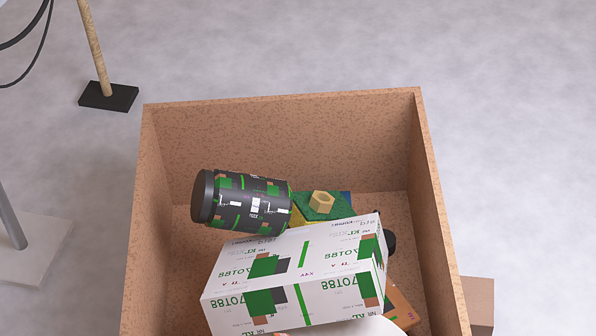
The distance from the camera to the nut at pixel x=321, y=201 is 125.1 cm.
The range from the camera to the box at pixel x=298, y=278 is 107.3 cm.
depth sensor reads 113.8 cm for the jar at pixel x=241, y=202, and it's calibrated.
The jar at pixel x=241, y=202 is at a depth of 113.8 cm.
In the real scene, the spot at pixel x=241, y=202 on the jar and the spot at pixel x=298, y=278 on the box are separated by 13.3 cm, point to point.
